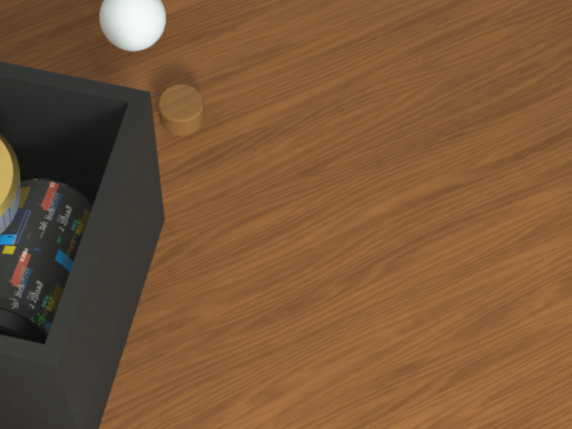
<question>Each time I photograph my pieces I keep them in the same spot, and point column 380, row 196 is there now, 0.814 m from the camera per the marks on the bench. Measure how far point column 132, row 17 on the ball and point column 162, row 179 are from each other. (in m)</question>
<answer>0.099</answer>
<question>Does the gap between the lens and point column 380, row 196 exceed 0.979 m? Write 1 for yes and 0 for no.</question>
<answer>0</answer>
